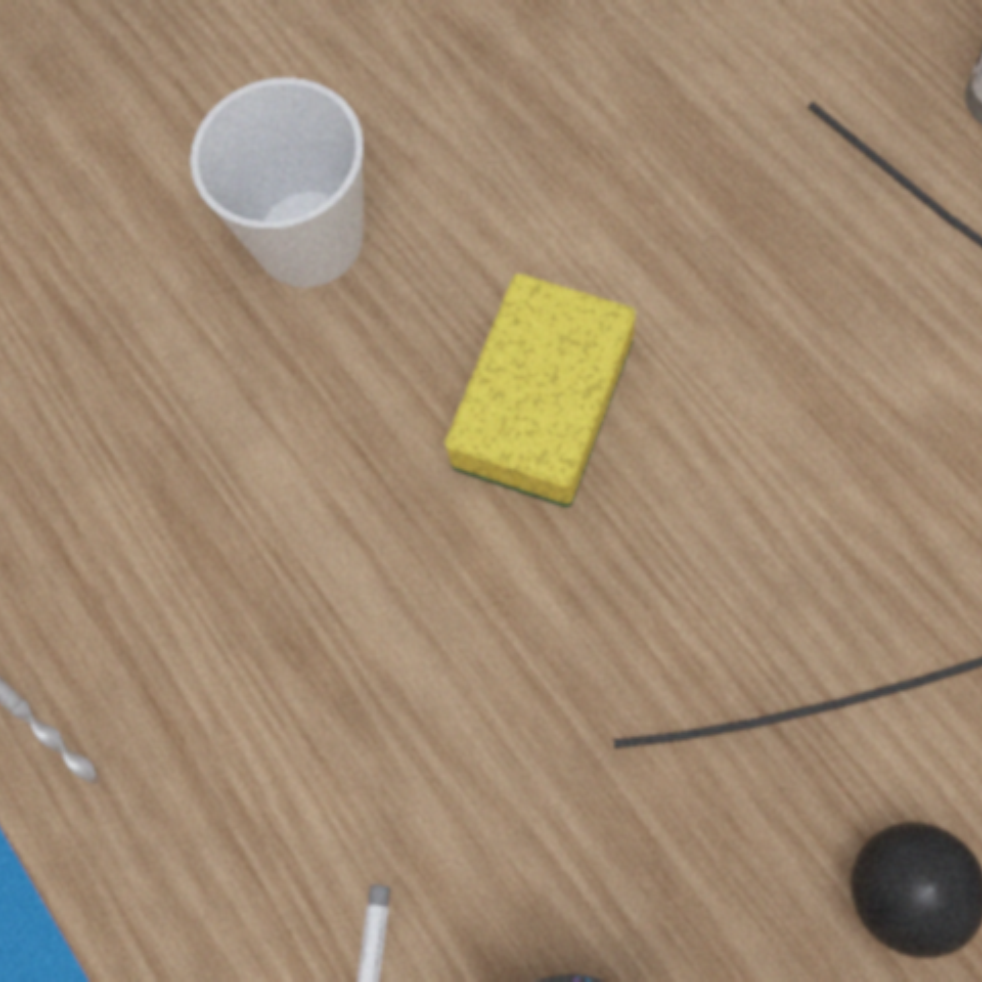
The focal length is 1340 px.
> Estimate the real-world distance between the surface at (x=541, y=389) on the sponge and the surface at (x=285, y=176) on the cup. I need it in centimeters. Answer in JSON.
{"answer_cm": 19.7}
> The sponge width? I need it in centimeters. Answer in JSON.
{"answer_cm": 6.9}
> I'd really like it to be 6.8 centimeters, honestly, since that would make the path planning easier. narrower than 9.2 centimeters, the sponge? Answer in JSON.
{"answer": true}
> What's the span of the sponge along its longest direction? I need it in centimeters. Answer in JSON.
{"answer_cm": 10.6}
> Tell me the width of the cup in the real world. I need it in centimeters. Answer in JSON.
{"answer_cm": 8.4}
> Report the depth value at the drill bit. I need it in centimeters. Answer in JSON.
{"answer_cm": 66.3}
